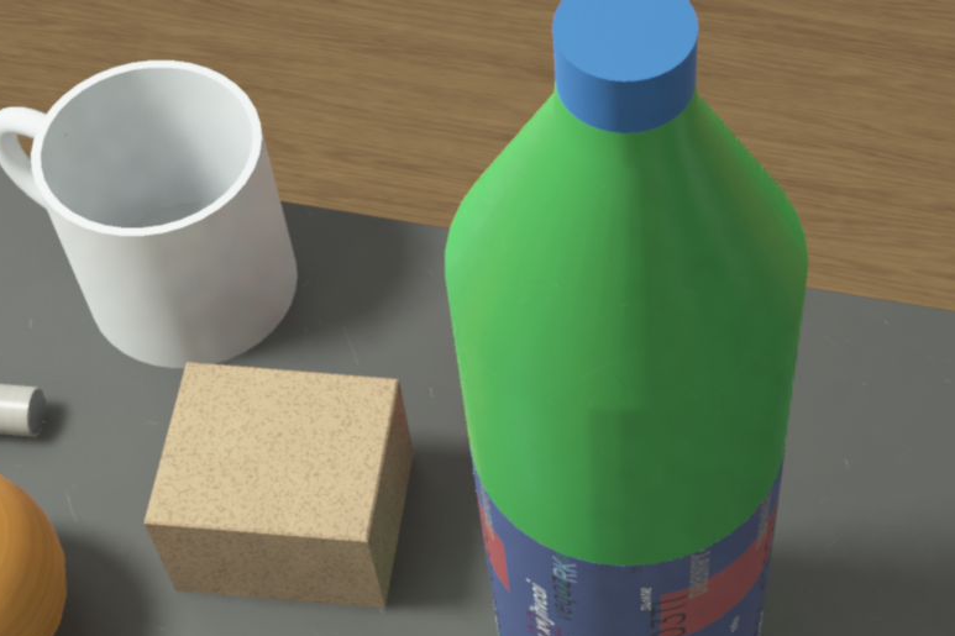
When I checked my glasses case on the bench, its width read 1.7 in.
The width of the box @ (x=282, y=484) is 3.4 in.
